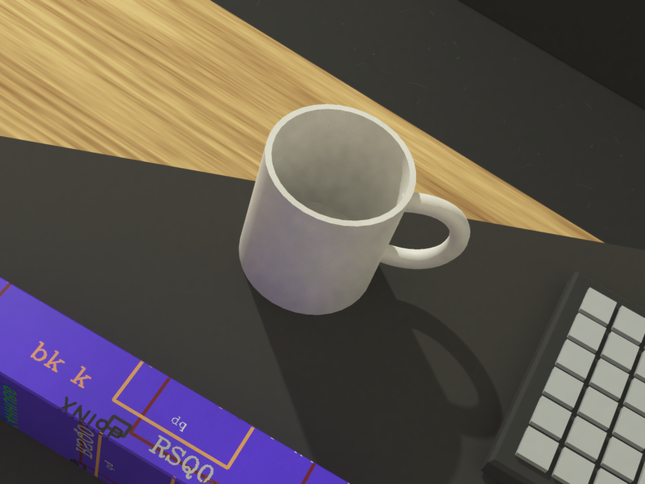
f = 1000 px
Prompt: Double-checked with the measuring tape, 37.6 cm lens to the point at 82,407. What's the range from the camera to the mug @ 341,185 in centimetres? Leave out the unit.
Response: 49.1

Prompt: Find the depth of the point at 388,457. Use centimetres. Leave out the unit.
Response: 43.9

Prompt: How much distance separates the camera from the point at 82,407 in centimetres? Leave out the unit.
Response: 37.6

